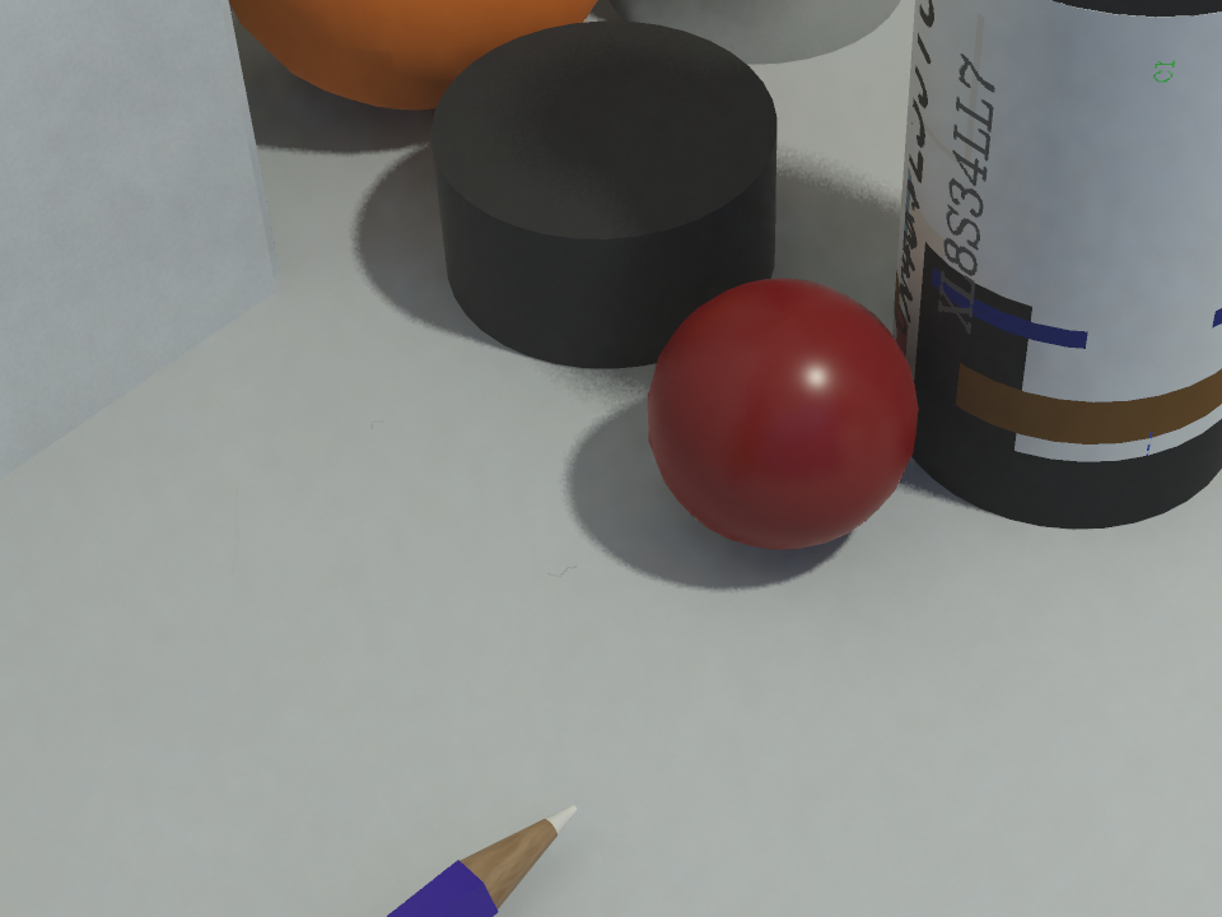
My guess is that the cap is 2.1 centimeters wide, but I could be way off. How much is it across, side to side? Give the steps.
Depth ≈ 37.3 cm
Endpoints: (439, 210), (775, 178)
Size in the image = √((775 − 439)² + (210 − 178)²) = 338 px
Focal length ≈ 2330 px
True size = depth × size in the image / focal length = 37.3 × 338 / 2330 = 5.4 cm
